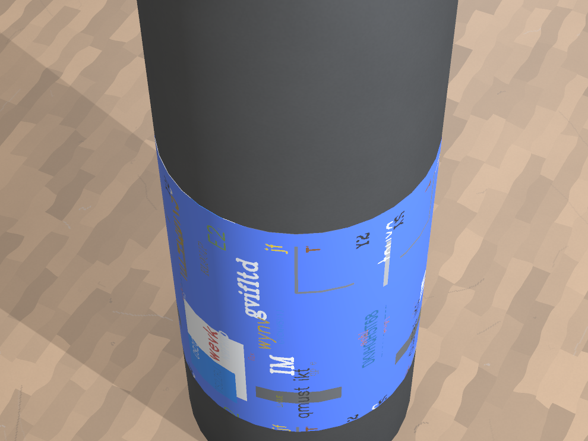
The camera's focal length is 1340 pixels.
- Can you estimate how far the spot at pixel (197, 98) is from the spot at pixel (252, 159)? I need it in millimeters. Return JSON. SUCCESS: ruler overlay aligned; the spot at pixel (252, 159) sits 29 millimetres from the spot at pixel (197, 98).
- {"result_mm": 29}
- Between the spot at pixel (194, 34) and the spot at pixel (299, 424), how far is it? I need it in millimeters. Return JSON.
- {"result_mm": 234}
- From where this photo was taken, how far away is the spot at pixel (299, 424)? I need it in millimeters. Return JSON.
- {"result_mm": 602}
